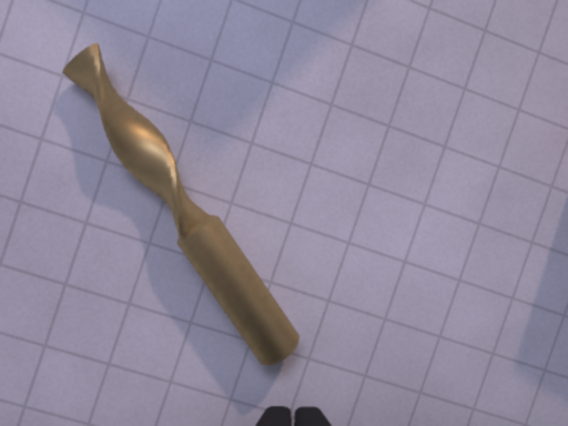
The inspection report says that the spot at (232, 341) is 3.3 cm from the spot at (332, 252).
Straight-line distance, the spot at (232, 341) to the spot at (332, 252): 3.3 cm.
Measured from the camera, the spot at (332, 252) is 11.9 cm away.
